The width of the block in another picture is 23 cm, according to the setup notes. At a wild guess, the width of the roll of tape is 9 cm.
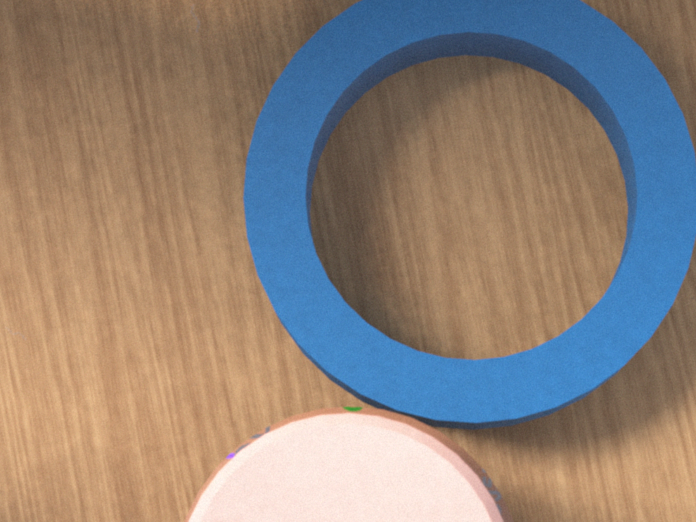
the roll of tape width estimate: 10 cm.
